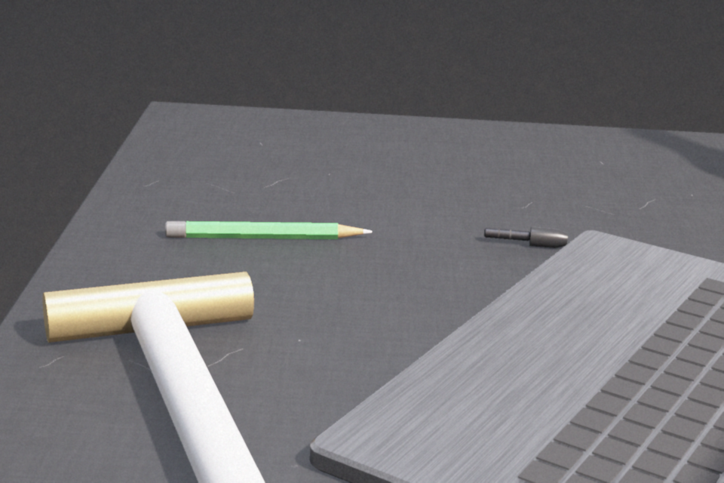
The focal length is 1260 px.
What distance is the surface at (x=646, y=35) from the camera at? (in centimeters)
434.8

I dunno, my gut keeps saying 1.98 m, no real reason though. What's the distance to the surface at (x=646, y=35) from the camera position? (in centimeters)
434.8

